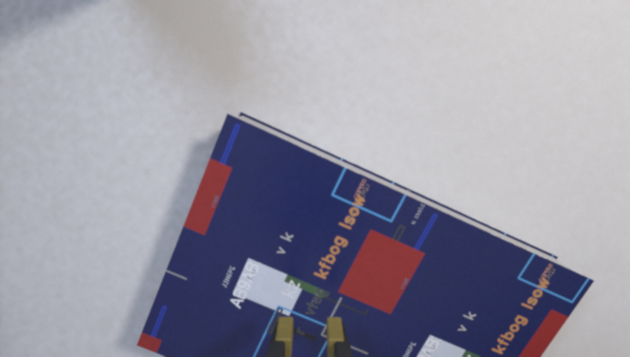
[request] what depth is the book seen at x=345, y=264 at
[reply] Estimated at 7 in.
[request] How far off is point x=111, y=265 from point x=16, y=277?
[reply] About 2.4 in.
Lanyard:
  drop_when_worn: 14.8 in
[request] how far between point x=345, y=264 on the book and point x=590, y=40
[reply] roughly 6.8 in
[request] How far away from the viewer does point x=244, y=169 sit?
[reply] 6.6 in or so.
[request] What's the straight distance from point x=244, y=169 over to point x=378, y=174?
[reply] Straight line: 3 in.
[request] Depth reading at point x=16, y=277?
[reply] Looks like 8.5 in.
